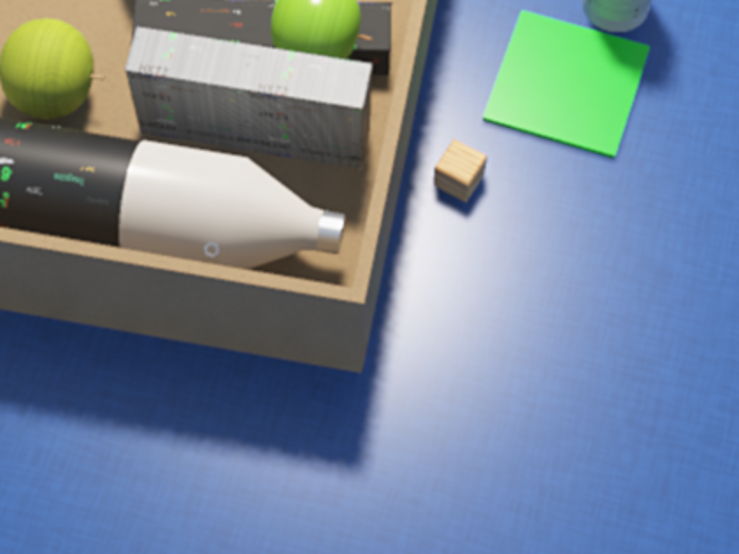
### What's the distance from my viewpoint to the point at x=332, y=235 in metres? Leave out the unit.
1.25

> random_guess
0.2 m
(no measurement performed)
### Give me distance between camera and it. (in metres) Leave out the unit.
1.25

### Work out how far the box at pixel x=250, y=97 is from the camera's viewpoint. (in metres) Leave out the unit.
1.27

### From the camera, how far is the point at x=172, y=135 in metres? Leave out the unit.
1.35

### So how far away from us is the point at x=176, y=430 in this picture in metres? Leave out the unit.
1.24

